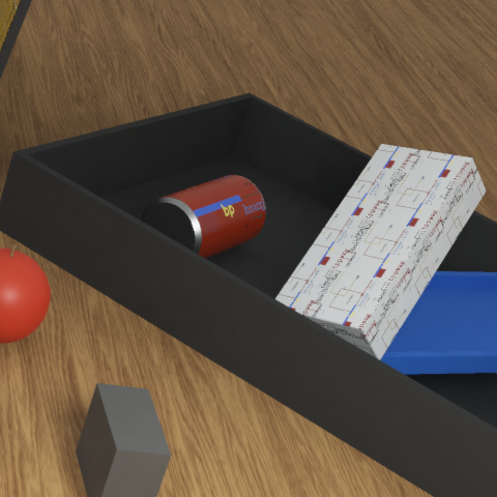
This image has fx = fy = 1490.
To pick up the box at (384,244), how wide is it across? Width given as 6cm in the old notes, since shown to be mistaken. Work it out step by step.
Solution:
Depth: about 125.6 cm
Edges: (339, 206), (437, 268)
Apparent size = sqrt((437 - 339)^2 + (268 - 206)^2) = 116 px
Actual size = depth * apparent size / focal length = 125.6 * 116 / 1490 = 9.8 cm
